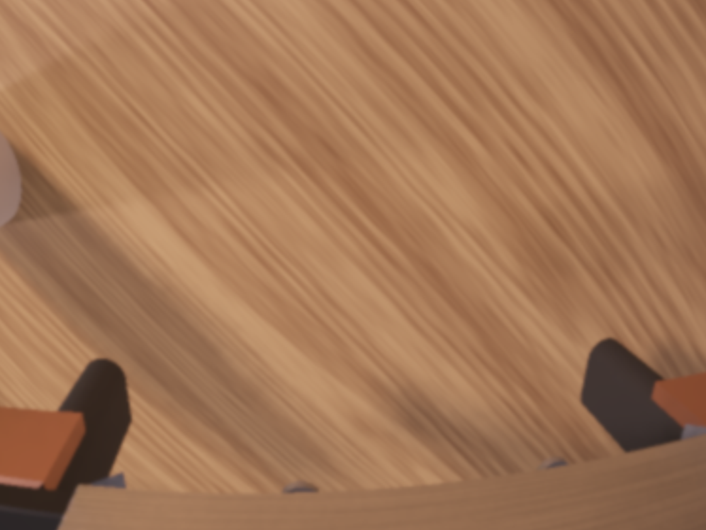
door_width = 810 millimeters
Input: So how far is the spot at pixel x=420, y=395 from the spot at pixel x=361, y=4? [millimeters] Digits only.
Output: 121
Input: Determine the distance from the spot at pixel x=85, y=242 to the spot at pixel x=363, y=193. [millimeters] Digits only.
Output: 98
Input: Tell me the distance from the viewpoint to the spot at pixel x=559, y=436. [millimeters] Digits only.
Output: 182
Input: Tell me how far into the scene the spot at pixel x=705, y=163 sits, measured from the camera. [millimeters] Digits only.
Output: 132
